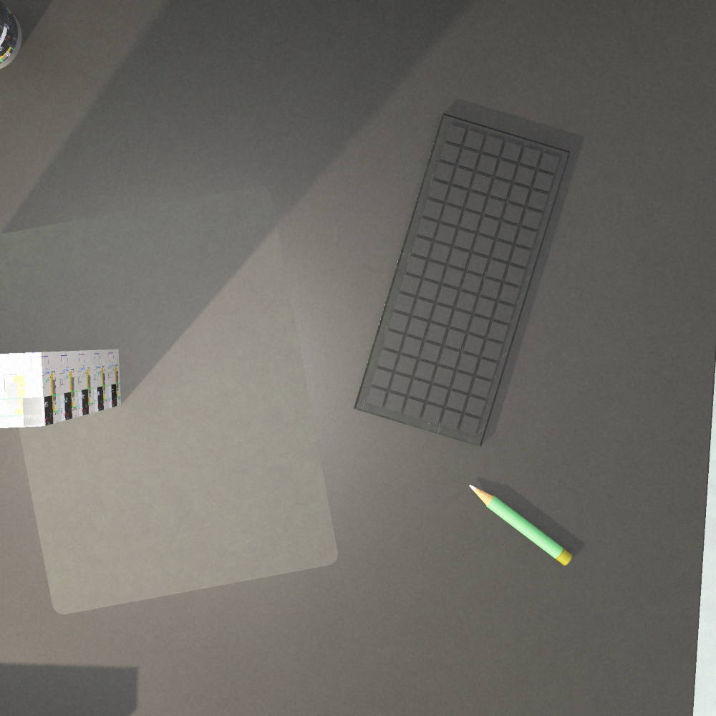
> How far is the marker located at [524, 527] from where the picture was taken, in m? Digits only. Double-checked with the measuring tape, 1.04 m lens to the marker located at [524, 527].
1.04
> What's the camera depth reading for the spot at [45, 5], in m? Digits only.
1.04
